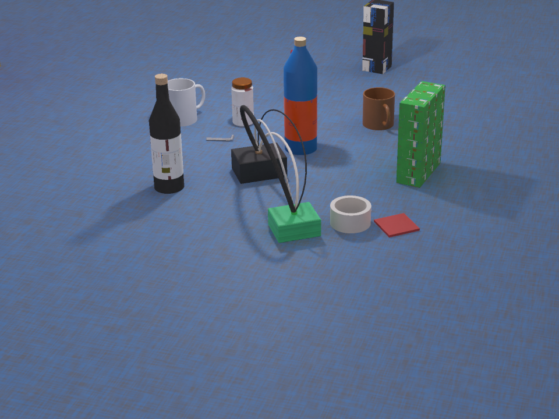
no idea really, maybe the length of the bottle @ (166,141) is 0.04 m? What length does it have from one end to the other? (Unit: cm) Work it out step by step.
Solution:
Depth ≈ 265.1 cm
Opposite edges: (161, 73), (169, 193)
Apparent size = sqrt((169 - 161)^2 + (193 - 73)^2) = 120 px
Focal length ≈ 1080 px
Physical size = depth * apparent size / focal length = 265.1 * 120 / 1080 = 29.5 cm
